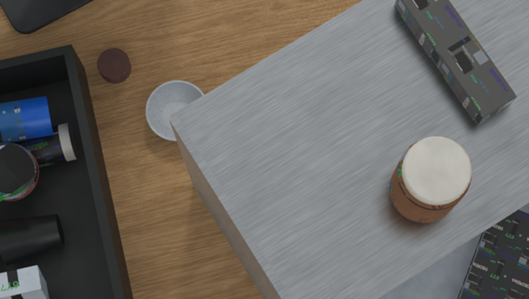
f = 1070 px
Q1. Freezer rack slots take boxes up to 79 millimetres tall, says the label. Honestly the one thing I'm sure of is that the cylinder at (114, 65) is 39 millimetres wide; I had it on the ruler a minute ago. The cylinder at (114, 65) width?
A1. 39 millimetres

